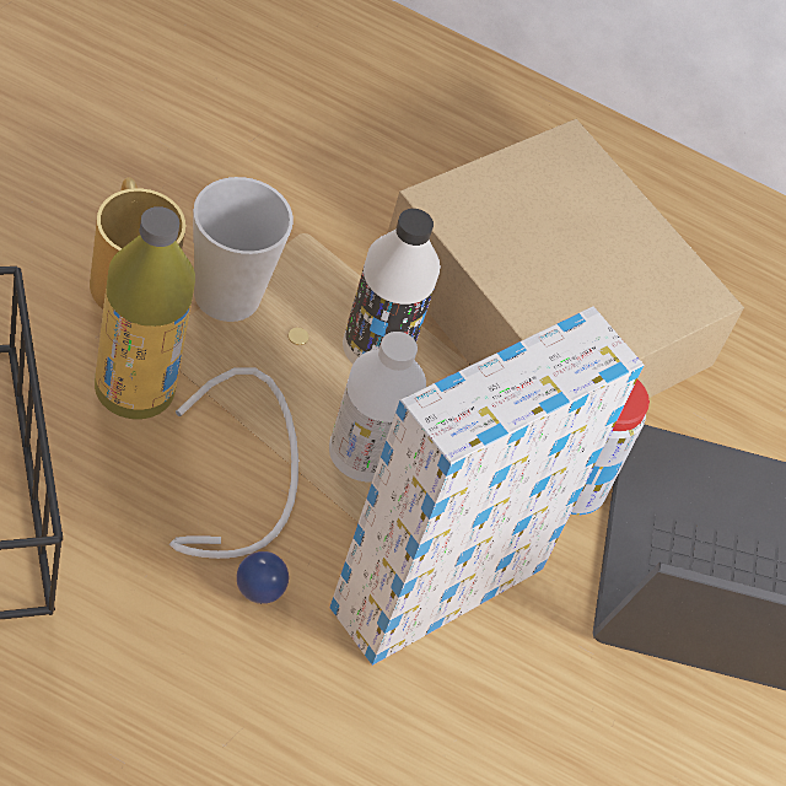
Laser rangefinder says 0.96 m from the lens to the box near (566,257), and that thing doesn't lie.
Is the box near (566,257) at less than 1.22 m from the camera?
yes
